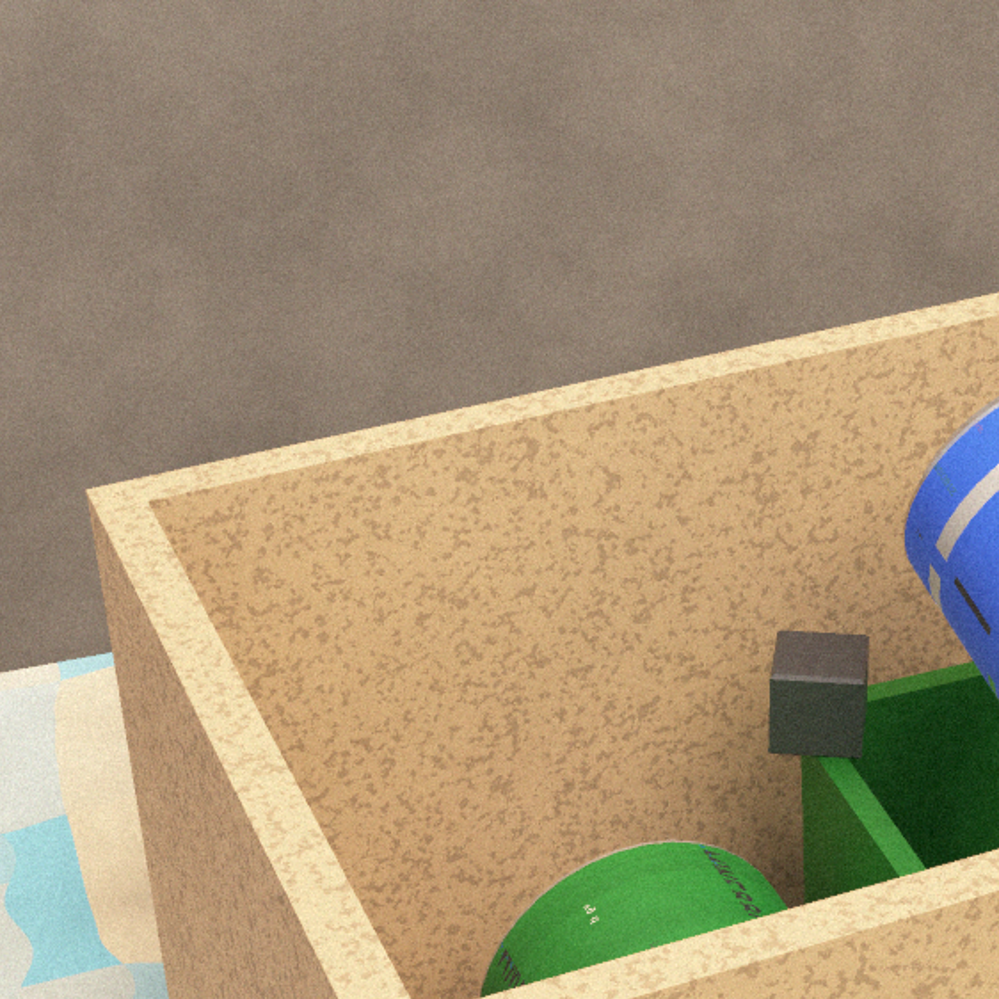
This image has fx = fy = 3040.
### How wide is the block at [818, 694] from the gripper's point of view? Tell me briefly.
0.8 inches or so.

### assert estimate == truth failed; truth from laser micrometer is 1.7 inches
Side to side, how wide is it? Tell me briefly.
The answer is 1.7 inches.

